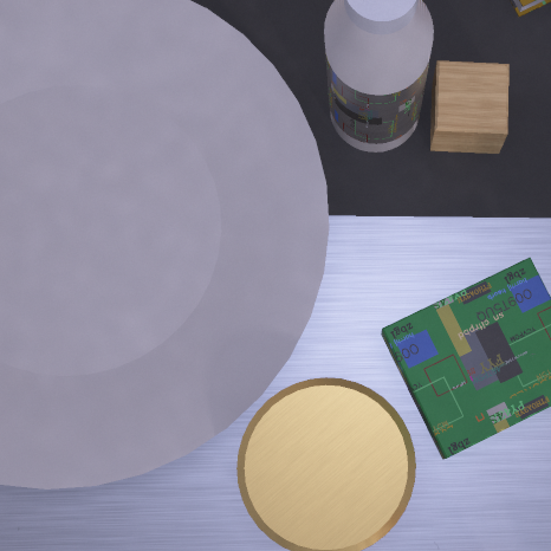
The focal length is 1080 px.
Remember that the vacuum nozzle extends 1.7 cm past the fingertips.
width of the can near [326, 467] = 8.4 cm
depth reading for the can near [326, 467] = 50.8 cm
